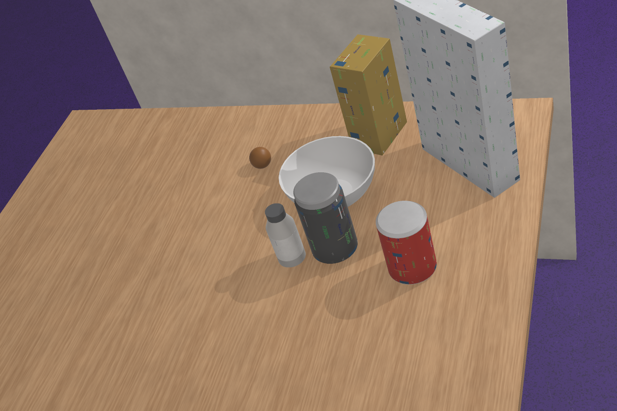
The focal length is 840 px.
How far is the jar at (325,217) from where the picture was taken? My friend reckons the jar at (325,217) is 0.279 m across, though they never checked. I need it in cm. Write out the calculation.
Actual size ≈ 7.3 cm
Edges: (302, 225), (348, 210)
Size in pixels = √((348 - 302)² + (225 - 210)²) = 48 px
Distance = focal length × actual size / size in pixels = 840 × 7.3 / 48 = 127.8 cm
